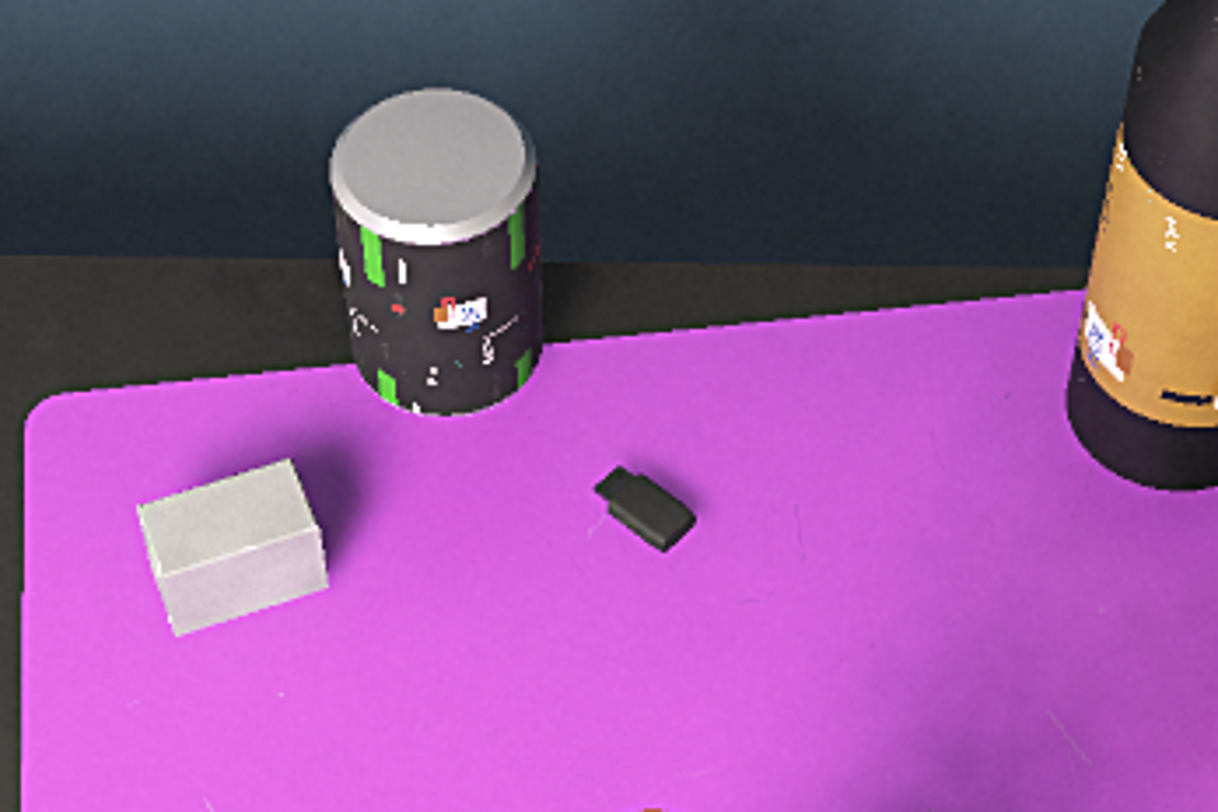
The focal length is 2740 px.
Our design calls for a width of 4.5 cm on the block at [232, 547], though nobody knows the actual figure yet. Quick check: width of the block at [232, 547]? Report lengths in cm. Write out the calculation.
Distance ≈ 96.2 cm
Edge pixels: (156, 571), (313, 520)
Size in the image = √((313 - 156)² + (571 - 520)²) = 165 px
Real size = distance × size in the image / focal length = 96.2 × 165 / 2740 = 5.8 cm
